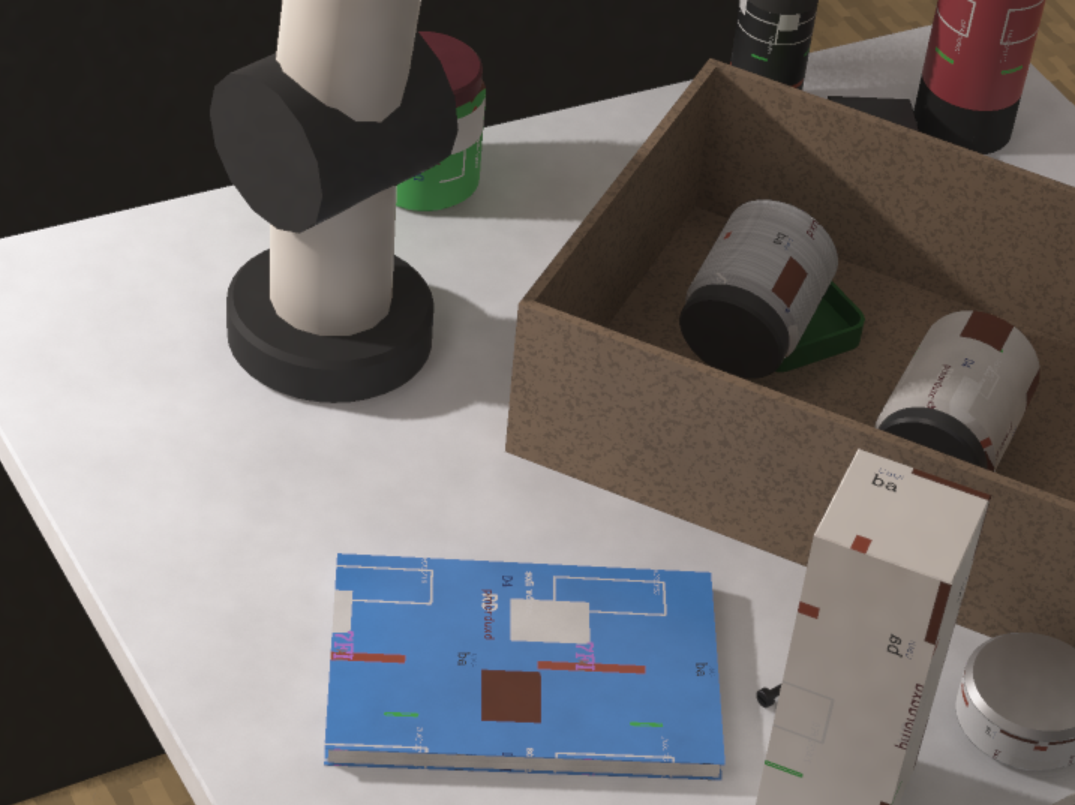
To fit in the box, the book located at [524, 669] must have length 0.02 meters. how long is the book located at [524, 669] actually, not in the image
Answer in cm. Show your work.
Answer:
Distance ≈ 145.5 cm
Edges: (329, 659), (717, 676)
Size in the image = √((717 - 329)² + (676 - 659)²) = 388 px
Focal length ≈ 2550 px
Actual size = distance · size in the image / focal length = 145.5 · 388 / 2550 = 22.1 cm
